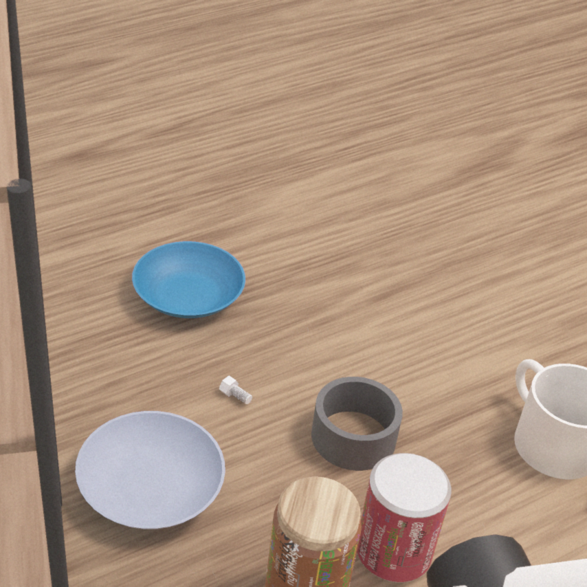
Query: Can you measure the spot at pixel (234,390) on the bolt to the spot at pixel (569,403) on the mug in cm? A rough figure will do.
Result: 37 centimeters.
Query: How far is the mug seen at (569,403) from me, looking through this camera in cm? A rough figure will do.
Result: 117 centimeters.
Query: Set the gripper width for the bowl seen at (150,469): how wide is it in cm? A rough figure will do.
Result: 15 centimeters.
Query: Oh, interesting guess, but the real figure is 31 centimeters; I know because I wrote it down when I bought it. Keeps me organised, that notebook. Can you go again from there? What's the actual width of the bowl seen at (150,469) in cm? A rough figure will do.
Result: 31 centimeters.
